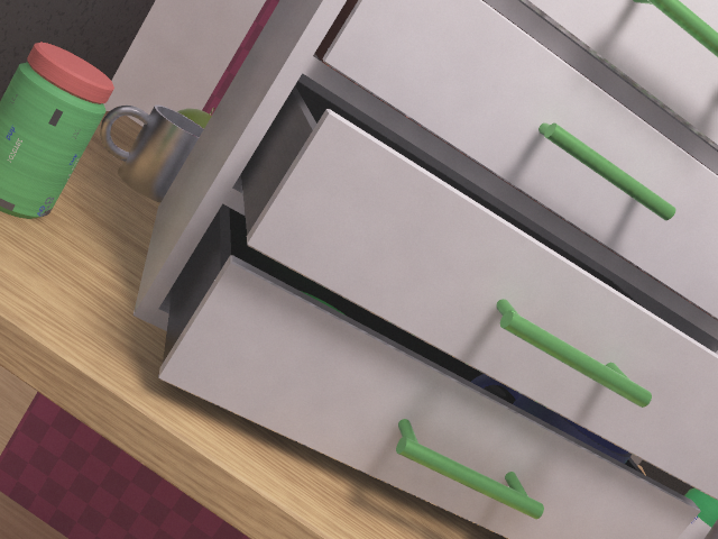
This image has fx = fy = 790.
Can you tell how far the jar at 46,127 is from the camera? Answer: 544 mm
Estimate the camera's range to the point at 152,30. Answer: 3138 mm
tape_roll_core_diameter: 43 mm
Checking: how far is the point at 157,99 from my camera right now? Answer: 3262 mm
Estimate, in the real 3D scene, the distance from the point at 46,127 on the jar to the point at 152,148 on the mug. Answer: 227 mm
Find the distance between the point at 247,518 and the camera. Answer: 455 mm
